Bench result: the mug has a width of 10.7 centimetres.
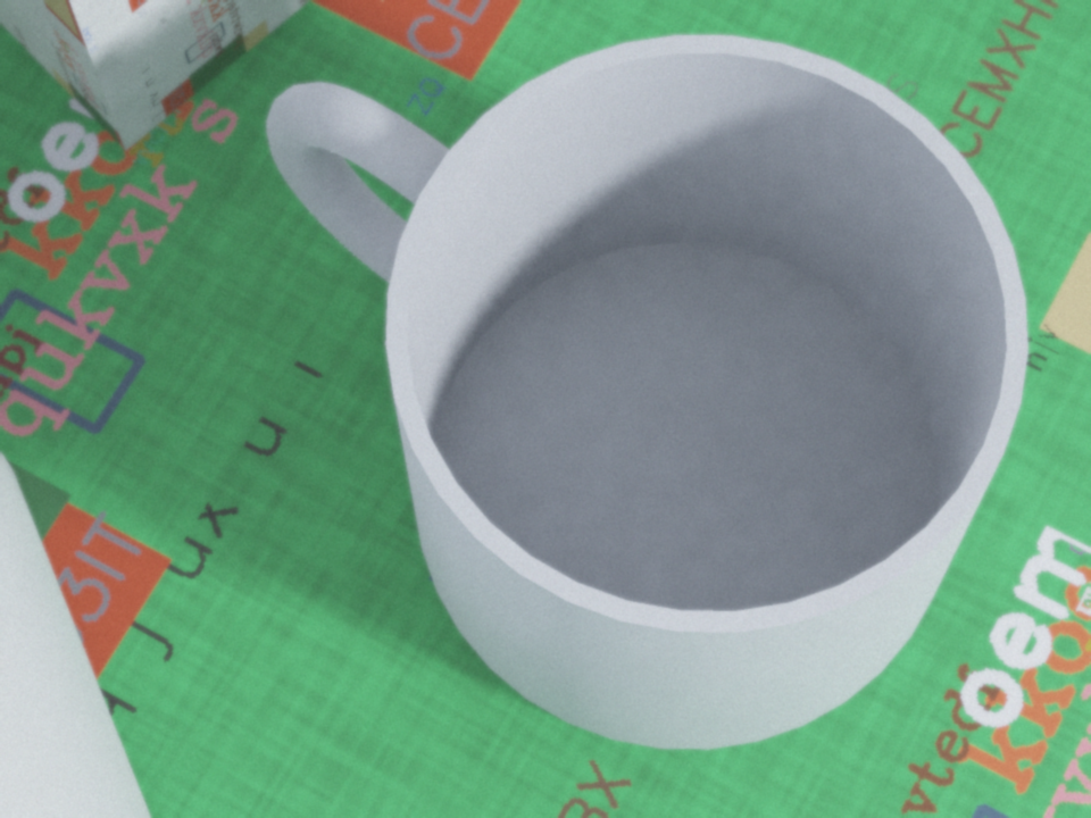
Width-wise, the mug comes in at 10.7 centimetres.
